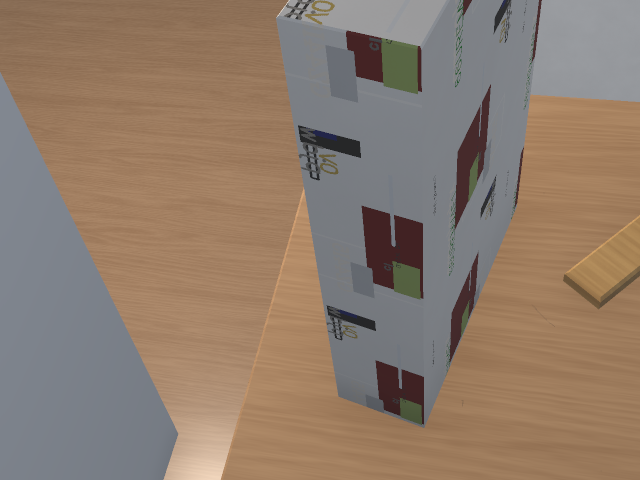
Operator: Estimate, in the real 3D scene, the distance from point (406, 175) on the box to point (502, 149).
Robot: 16.6 centimeters
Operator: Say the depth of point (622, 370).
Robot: 54.4 centimeters
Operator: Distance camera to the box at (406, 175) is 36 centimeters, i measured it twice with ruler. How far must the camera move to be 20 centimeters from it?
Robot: 16 centimeters
